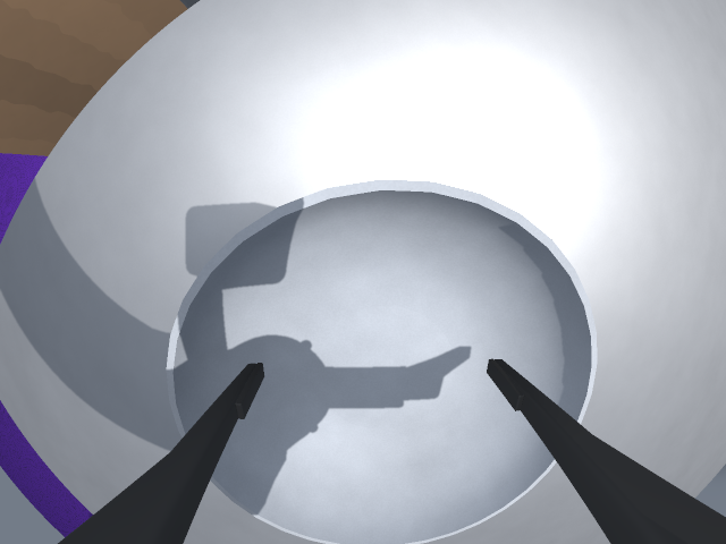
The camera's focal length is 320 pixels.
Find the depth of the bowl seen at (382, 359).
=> Around 14.5 centimetres.
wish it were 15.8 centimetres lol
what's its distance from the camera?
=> The depth is 14.5 centimetres.
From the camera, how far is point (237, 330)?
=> The camera is 12.3 centimetres from point (237, 330).
